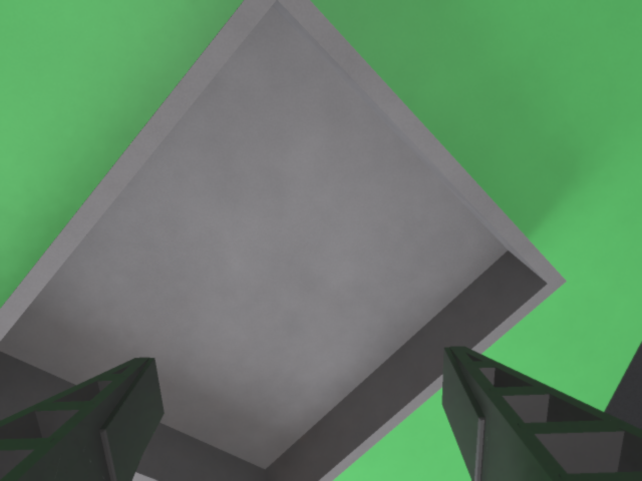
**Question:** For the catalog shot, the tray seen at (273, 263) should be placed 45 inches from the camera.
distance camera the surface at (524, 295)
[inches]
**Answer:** 9 inches

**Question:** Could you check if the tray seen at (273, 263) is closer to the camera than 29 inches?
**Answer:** yes

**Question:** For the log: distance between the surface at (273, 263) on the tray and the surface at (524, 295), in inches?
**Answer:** 5 inches

